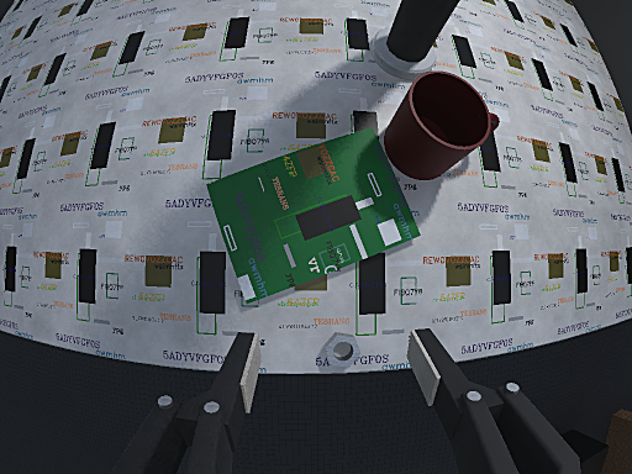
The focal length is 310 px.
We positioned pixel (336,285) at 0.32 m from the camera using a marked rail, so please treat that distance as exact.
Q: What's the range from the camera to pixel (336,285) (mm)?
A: 320 millimetres.
